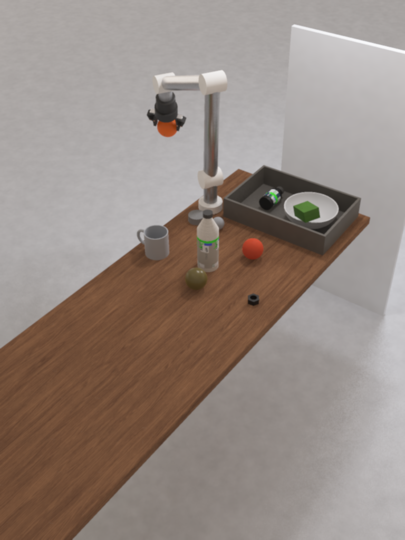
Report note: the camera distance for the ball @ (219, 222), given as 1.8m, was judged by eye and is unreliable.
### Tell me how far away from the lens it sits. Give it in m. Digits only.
2.25

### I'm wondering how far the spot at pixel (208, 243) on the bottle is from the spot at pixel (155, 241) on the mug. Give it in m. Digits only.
0.18

